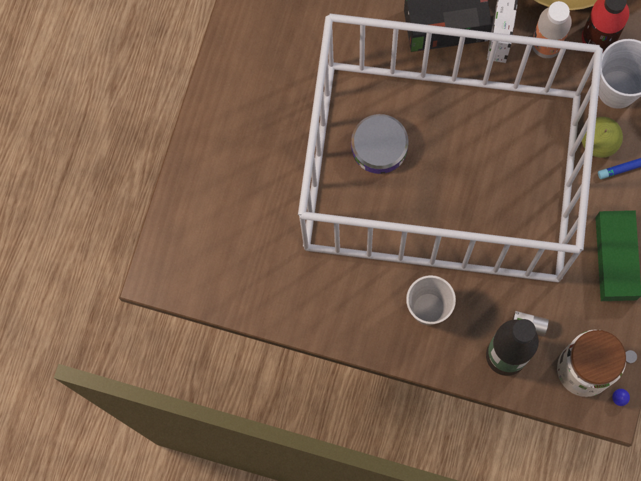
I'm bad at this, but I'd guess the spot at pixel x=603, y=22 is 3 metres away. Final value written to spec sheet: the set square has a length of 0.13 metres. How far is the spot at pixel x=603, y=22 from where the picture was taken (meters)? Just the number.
2.16
